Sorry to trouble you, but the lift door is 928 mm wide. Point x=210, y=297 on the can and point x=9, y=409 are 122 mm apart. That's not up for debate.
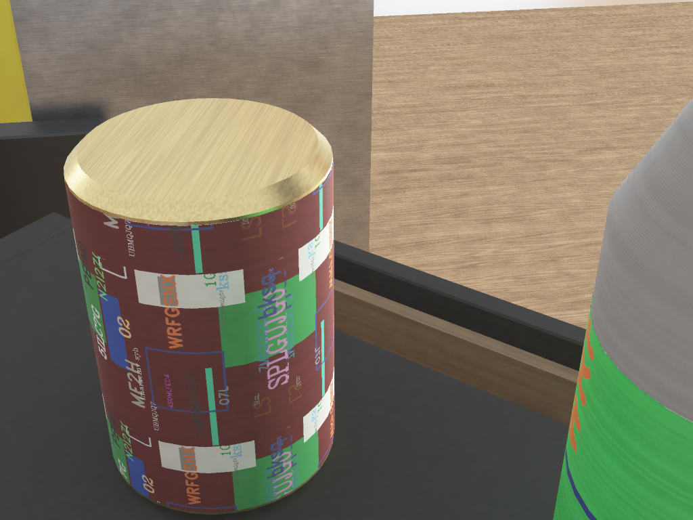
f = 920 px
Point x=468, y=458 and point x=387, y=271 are 138 mm apart.
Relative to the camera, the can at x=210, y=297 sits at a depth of 225 mm.
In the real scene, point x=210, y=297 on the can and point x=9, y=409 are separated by 122 mm, point to point.
